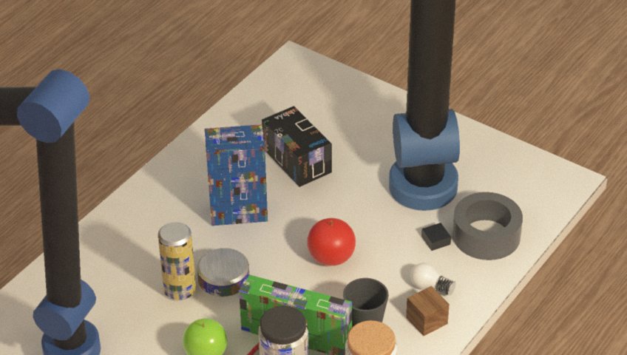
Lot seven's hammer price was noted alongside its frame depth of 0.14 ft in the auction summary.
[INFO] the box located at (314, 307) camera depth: 7.8 ft
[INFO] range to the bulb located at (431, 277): 8.2 ft
